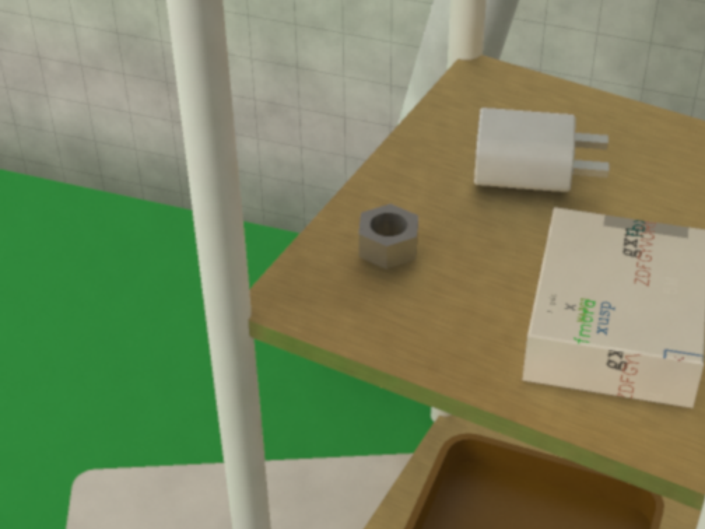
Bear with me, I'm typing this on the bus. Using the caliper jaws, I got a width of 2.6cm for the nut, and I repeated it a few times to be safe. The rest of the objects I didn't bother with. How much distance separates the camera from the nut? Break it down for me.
Physical size = 2.6 cm (as stated)
Edge pixels: (358, 236), (417, 236)
Apparent size = 417 - 358 = 59 px
Focal length ~ 1290 px
Distance = focal length * physical size / apparent size = 1290 * 2.6 / 59 = 56.8 cm
